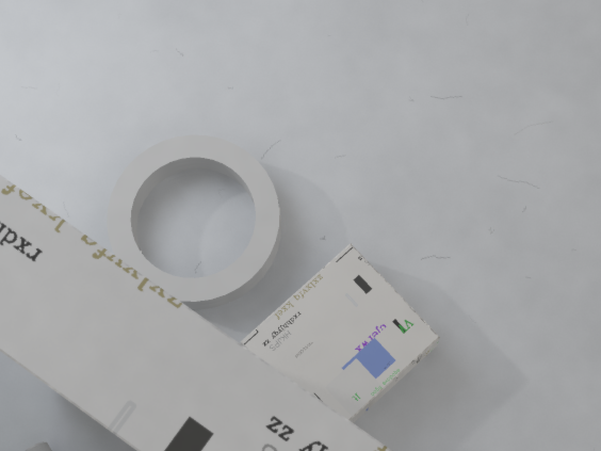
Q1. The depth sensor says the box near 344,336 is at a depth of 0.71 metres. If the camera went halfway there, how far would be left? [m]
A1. Going by the figure you gave, it's 0.355 metres.

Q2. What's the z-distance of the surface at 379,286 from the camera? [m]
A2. The depth is 0.716 metres.

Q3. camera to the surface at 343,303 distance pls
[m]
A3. Depth: 0.715 metres.

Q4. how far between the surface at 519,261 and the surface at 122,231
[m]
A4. I get 0.216 metres.

